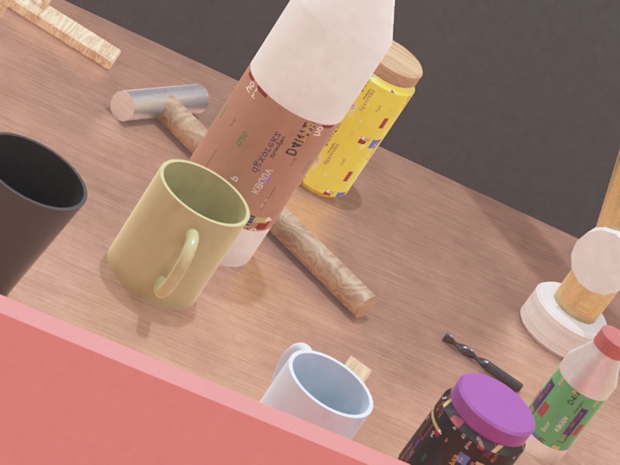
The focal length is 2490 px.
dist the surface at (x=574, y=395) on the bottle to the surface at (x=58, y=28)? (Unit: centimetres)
57 cm

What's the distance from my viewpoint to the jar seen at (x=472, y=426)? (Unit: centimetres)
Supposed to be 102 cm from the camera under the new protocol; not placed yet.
186 cm

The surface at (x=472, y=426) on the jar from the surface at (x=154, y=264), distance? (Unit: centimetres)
28 cm

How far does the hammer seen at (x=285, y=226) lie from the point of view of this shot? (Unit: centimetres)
214 cm

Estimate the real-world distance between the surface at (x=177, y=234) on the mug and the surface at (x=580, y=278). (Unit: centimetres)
47 cm

